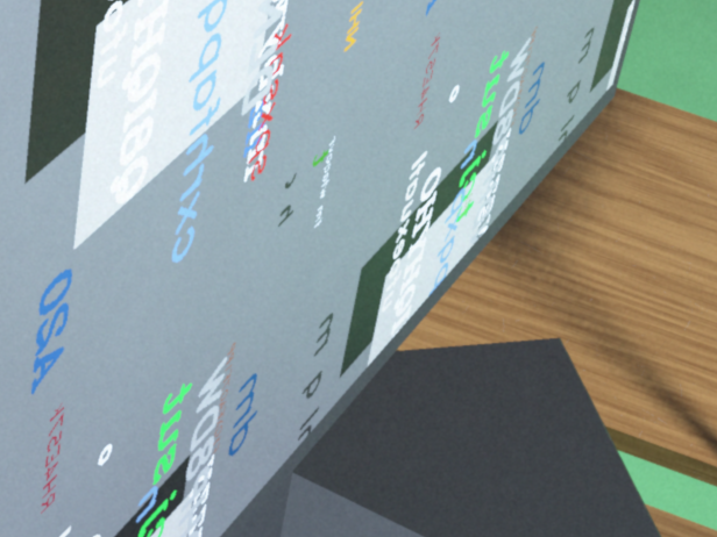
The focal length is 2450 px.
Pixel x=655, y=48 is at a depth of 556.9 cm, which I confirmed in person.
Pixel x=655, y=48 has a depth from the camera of 556.9 cm.
